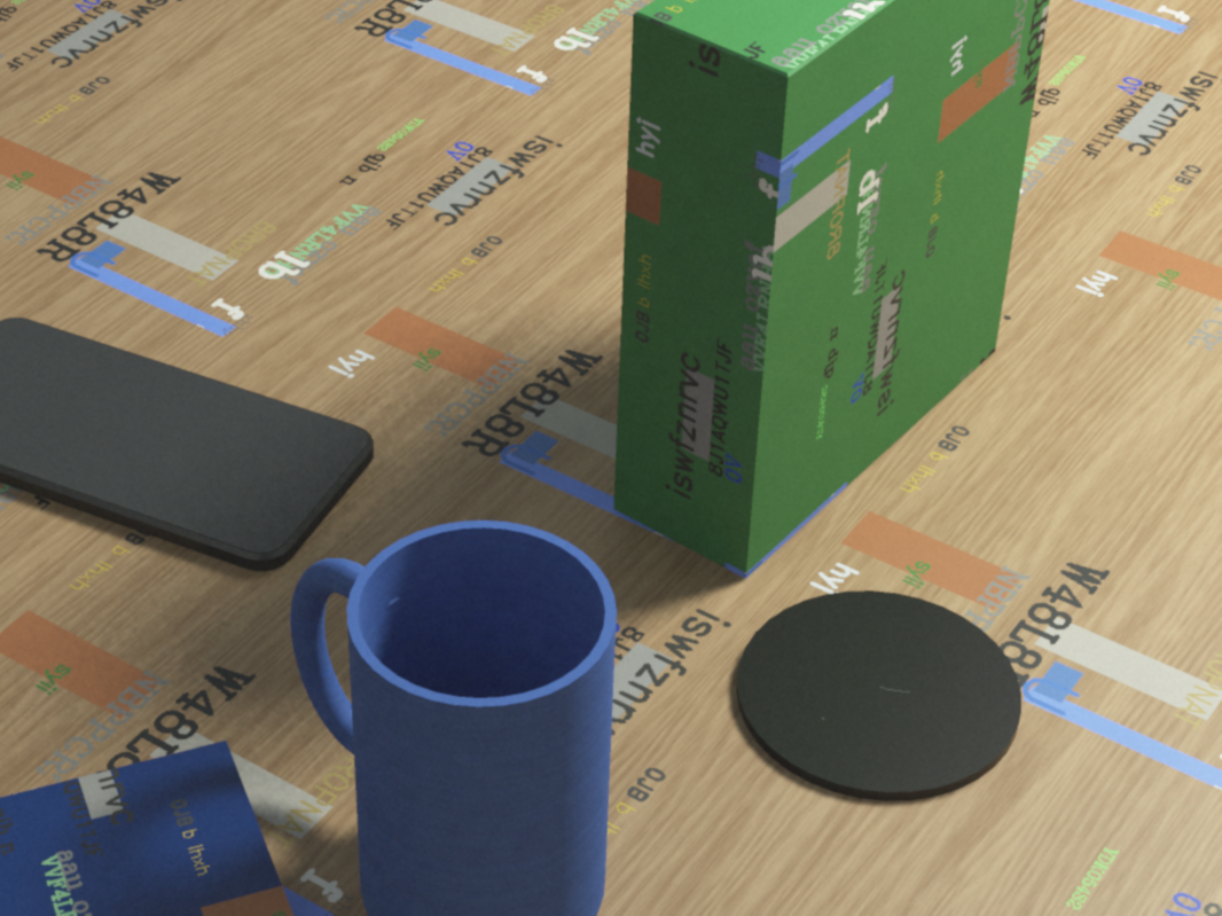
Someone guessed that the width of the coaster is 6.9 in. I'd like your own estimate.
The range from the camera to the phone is 35.9 in.
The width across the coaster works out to 3.5 in.
